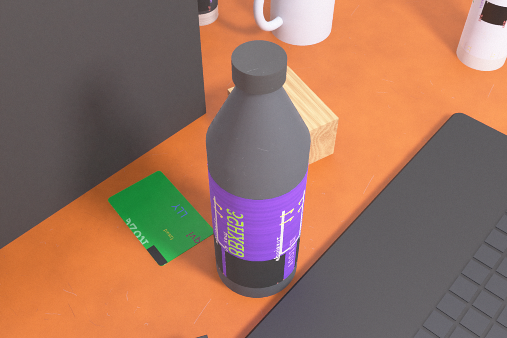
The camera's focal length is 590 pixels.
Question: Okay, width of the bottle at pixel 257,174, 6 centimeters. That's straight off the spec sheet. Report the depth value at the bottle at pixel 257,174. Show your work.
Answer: Physical size = 6.0 cm (from the question)
Edge pixels: (207, 163), (307, 174)
Size in pixels = sqrt((307 - 207)^2 + (174 - 163)^2) = 101 px
Depth = focal length * physical size / size in pixels = 590 * 6.0 / 101 = 35.0 cm
